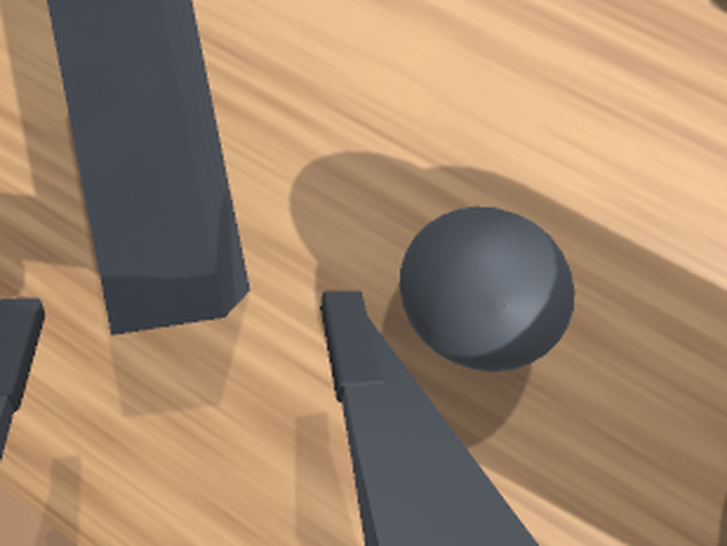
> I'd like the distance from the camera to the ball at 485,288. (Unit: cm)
15.1 cm
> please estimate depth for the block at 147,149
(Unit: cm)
15 cm
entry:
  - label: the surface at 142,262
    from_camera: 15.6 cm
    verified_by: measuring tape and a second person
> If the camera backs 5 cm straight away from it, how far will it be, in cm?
20.6 cm
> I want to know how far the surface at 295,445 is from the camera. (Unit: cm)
20.3 cm
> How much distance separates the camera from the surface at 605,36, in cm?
18.1 cm
